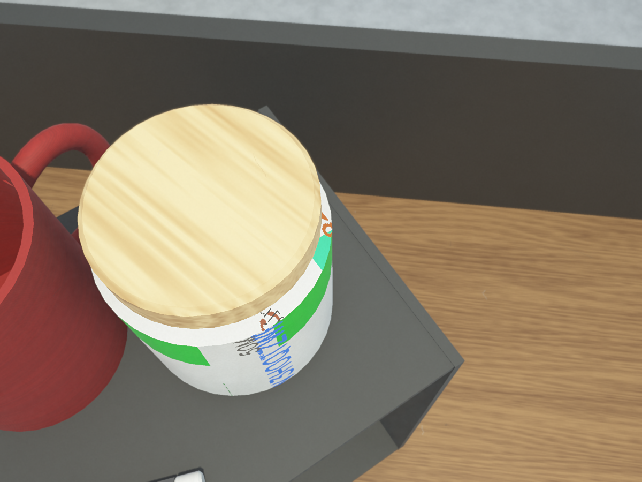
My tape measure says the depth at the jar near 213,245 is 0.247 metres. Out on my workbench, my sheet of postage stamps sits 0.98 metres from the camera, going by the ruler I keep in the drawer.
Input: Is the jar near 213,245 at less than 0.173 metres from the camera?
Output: No.
